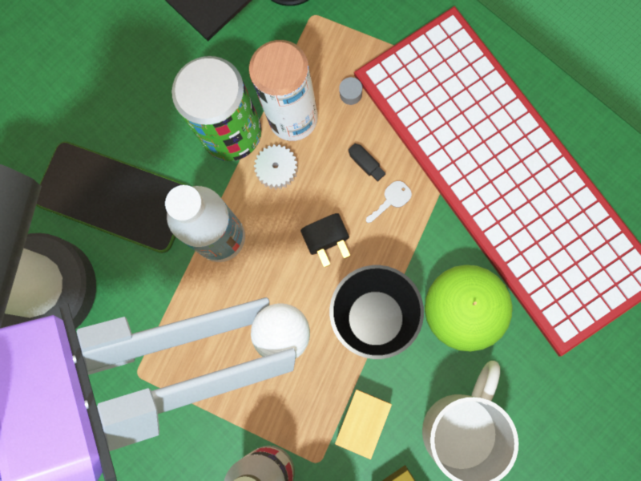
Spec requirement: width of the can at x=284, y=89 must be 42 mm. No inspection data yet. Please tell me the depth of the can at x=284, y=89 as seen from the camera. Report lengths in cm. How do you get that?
True size ≈ 5.1 cm
Endpoints: (258, 95), (311, 85)
Size in pixels = sqrt((311 - 258)^2 + (95 - 85)^2) = 54 px
Focal length ≈ 720 px
Depth = focal length * true size / size in pixels = 720 * 5.1 / 54 = 68.0 cm
